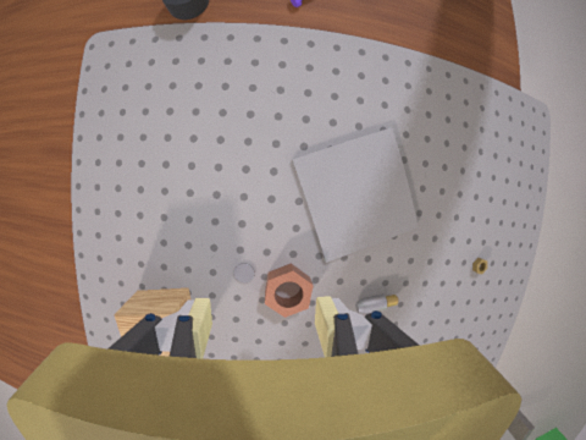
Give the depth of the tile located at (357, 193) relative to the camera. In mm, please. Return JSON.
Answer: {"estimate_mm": 250}
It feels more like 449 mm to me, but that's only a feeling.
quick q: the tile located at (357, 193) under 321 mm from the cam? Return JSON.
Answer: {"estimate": true}
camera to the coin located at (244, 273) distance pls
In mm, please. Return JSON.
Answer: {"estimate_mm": 256}
